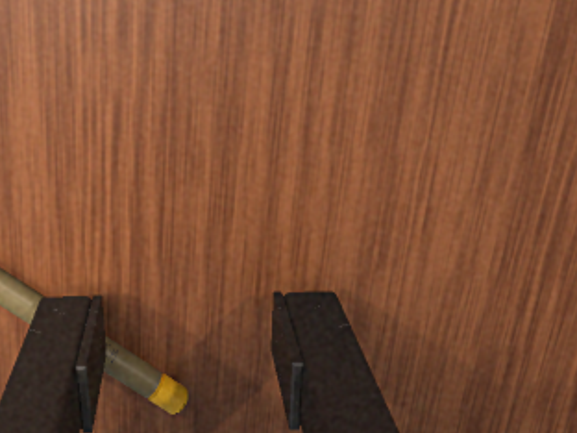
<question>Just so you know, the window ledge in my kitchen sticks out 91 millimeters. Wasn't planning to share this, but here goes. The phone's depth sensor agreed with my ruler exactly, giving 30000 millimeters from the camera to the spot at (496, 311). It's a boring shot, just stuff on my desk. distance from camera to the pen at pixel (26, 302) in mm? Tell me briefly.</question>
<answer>Somewhere near 137 millimeters.</answer>
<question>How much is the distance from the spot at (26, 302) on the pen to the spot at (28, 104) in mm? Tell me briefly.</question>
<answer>It's about 47 millimeters.</answer>
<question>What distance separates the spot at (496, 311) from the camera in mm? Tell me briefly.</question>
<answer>I think there's been a mix-up: it looks like 165 millimeters, not 30000 millimeters.</answer>
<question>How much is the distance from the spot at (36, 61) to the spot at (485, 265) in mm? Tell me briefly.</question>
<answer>About 115 millimeters, straight-line.</answer>
